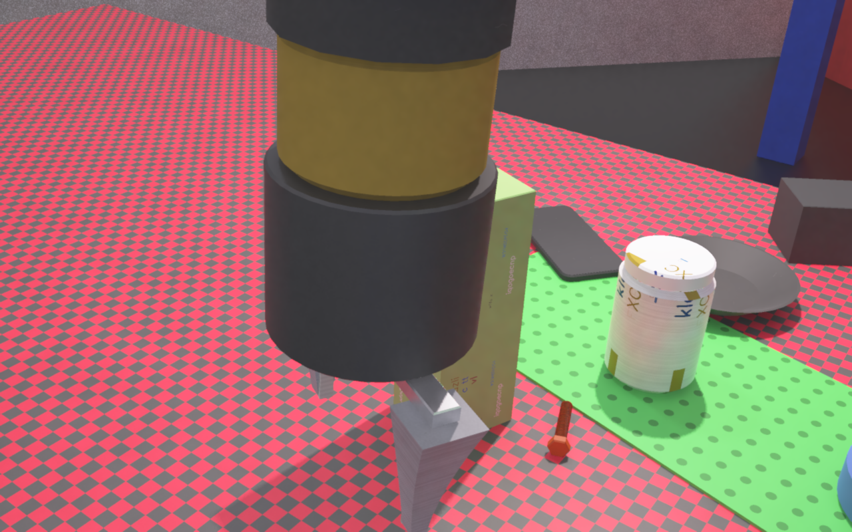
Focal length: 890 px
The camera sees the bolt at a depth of 0.705 m.
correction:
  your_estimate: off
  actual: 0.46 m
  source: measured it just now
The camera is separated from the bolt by 0.46 m.
